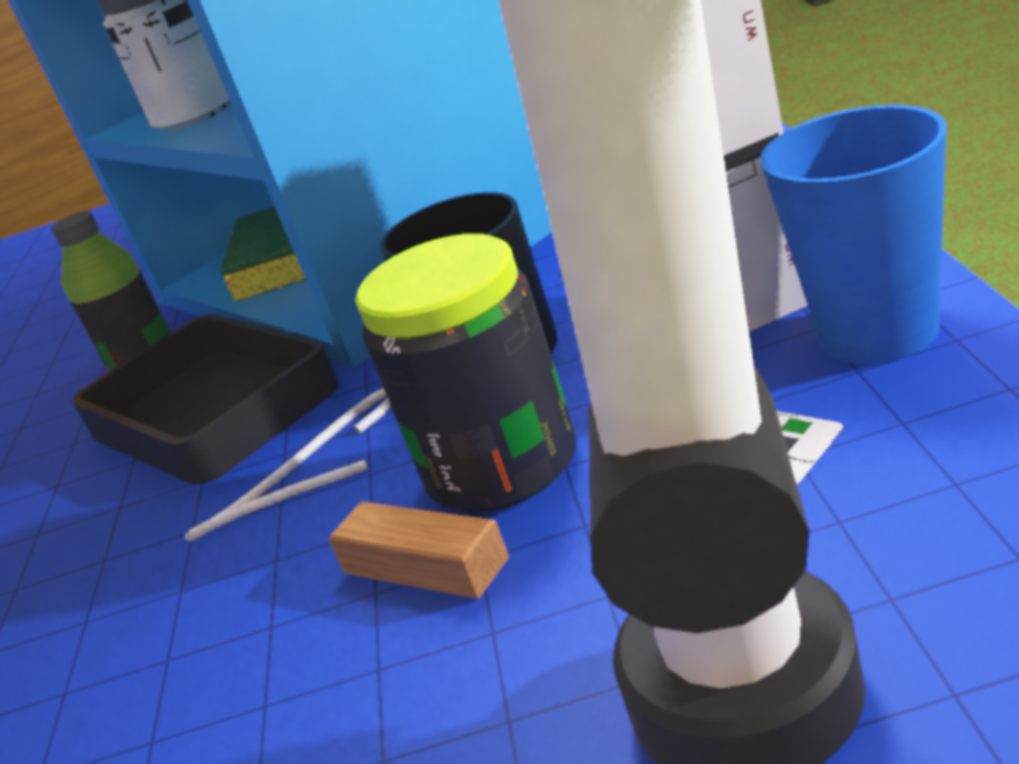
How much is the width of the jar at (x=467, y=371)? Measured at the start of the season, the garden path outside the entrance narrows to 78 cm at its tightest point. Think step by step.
Distance from the camera ~ 56.2 cm
Endpoints: (389, 401), (547, 348)
Apparent size = sqrt((547 - 389)**2 + (401 - 348)**2) = 167 px
Focal length ~ 1130 px
Real size = distance from the camera * apparent size / focal length = 56.2 * 167 / 1130 = 8.3 cm
